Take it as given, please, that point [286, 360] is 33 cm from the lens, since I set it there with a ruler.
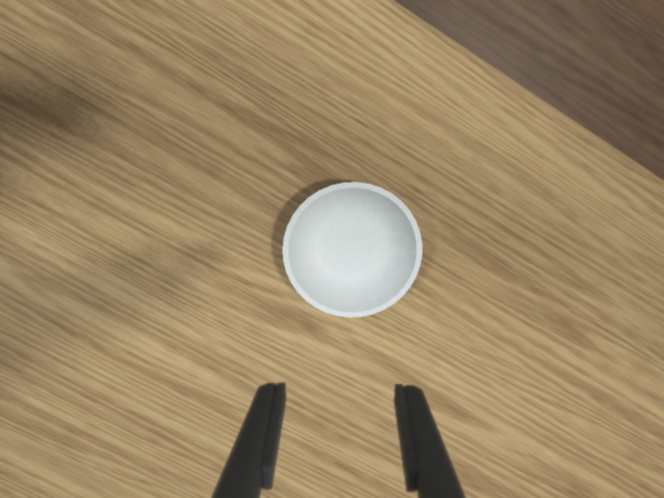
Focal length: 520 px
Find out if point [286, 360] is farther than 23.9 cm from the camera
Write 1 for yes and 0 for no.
1
